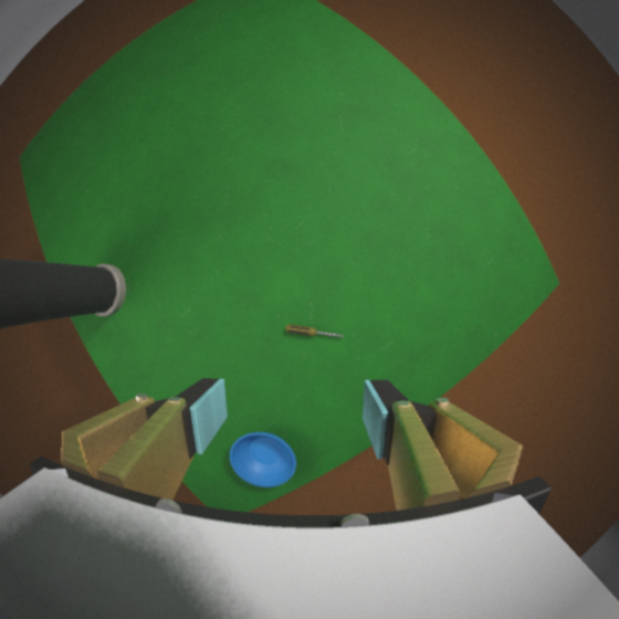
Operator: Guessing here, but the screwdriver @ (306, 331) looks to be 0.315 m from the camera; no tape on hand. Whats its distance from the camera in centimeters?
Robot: 41.1
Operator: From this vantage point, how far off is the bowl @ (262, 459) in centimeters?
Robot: 43.3
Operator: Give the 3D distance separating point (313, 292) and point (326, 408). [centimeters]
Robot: 17.9
